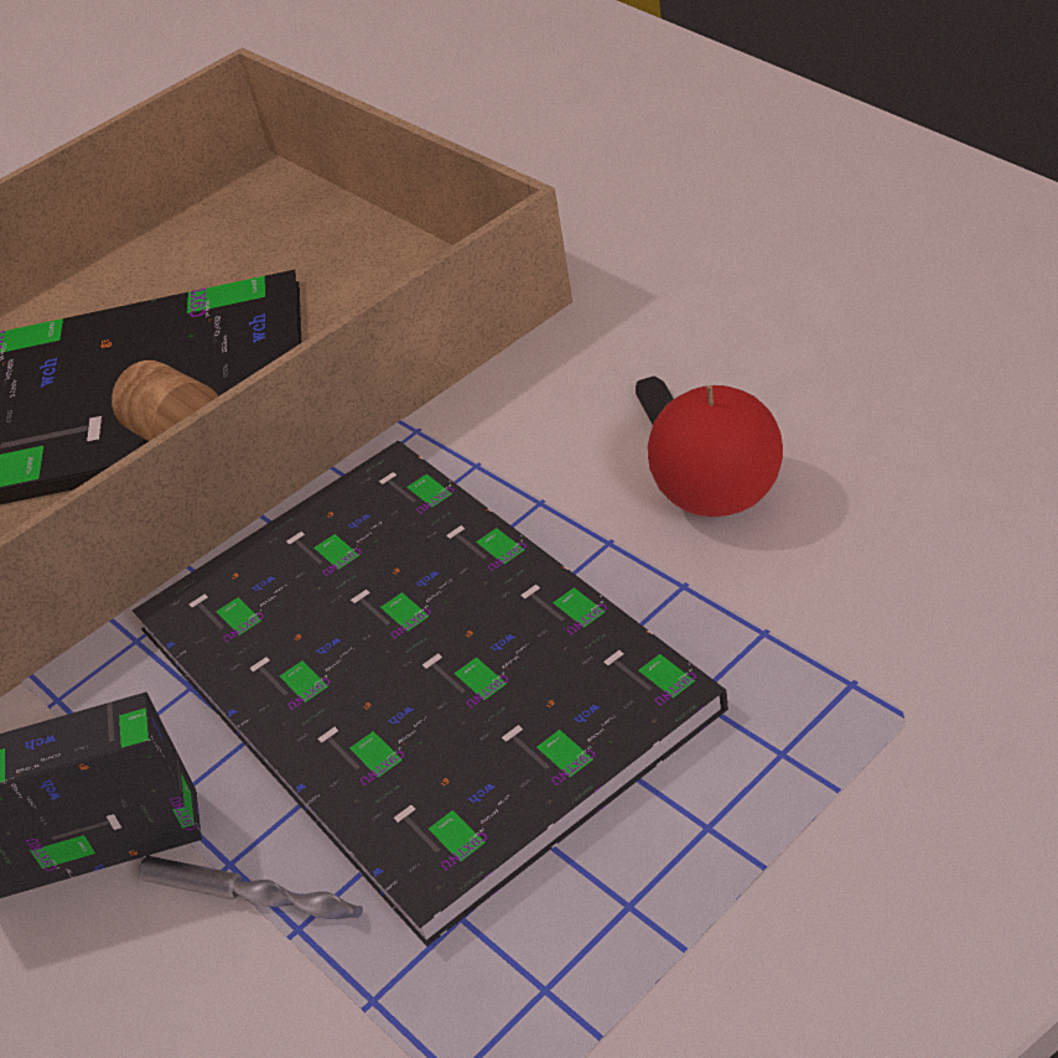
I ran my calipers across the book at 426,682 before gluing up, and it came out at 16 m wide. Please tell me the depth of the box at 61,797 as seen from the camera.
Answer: 60 cm
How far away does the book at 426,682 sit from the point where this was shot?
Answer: 66 cm
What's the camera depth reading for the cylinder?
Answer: 77 cm
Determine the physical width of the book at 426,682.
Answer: It looks closer to 16 cm, so I'd double-check that 16 m.
